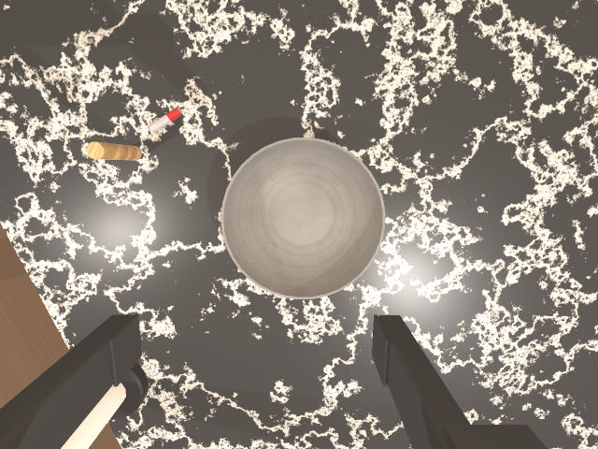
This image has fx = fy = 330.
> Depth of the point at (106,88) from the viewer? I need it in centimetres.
Approximately 41.6 cm
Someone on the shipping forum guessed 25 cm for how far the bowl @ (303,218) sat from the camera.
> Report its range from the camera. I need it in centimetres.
Approximately 44 cm
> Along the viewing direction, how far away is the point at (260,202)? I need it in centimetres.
Approximately 43.1 cm
